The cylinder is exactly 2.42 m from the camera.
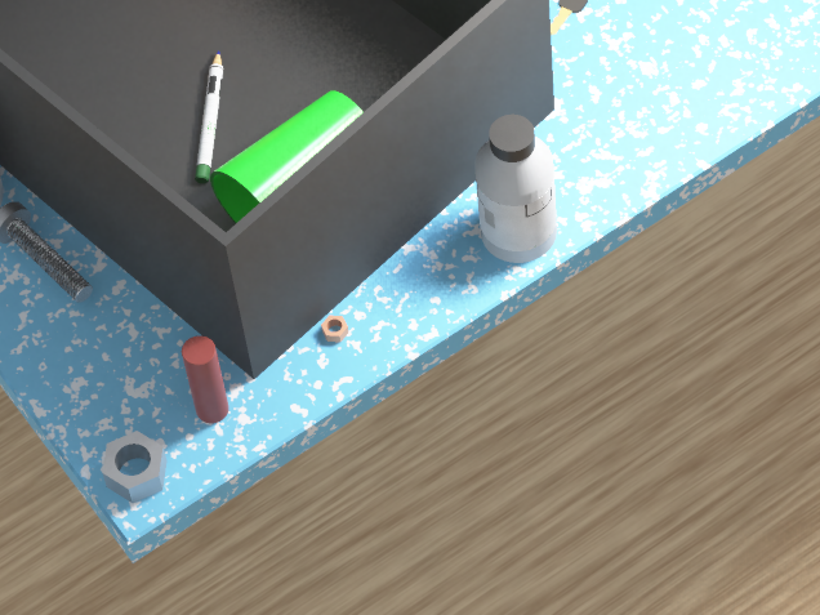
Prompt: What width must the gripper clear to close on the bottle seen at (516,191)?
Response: 0.06 m

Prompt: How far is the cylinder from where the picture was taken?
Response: 2.42 m

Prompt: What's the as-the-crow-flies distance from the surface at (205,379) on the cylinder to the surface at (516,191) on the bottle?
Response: 0.29 m

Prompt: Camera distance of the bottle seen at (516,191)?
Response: 2.44 m

